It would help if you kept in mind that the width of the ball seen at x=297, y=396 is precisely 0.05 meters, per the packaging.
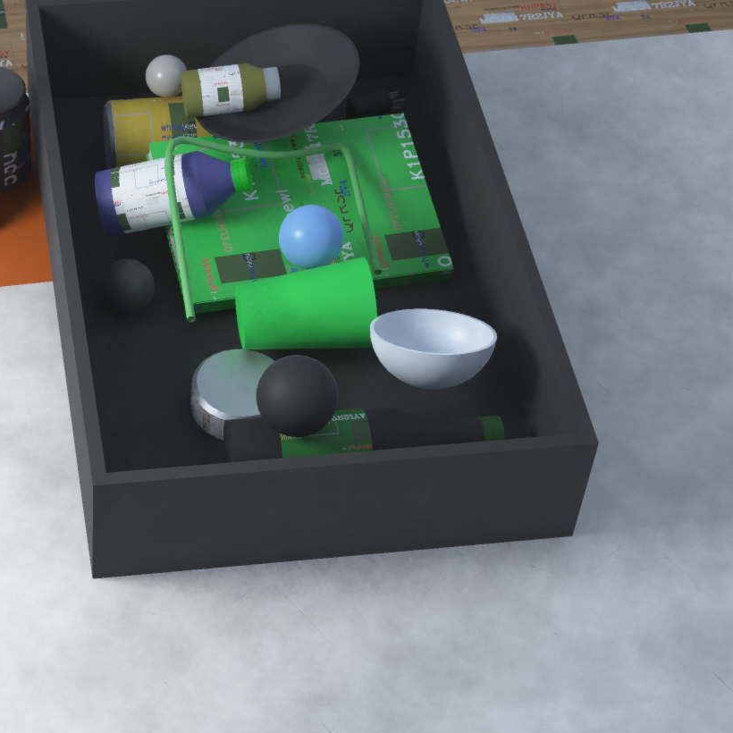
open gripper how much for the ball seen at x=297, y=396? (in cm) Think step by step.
Actual size = 5.0 cm (your figure)
Answer: 5.0 cm
